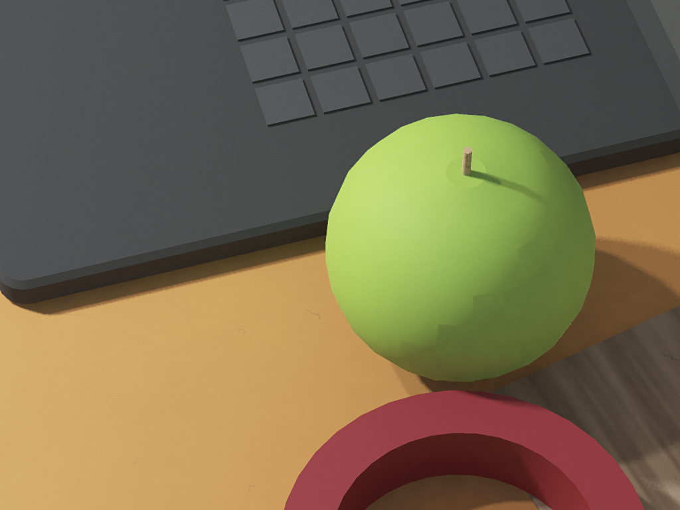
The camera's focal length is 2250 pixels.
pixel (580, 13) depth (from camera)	76.1 centimeters
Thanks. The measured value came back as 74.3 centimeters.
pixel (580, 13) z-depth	74.3 centimeters
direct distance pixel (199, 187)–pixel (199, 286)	3.2 centimeters
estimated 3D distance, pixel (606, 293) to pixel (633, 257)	1.6 centimeters
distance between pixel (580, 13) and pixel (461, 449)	17.5 centimeters
